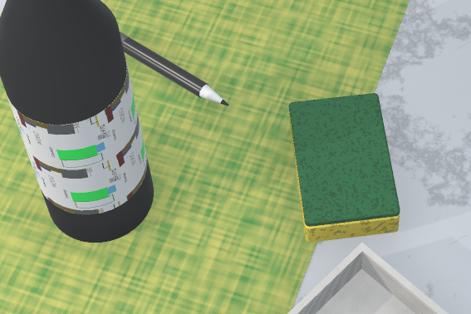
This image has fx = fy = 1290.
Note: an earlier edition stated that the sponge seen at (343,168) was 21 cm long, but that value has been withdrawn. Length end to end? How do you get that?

Distance ~ 91.8 cm
Edge pixels: (334, 97), (354, 236)
Apparent size = sqrt((354 - 334)**2 + (236 - 97)**2) = 140 px
Physical size = distance * apparent size / focal length = 91.8 * 140 / 1290 = 10.0 cm
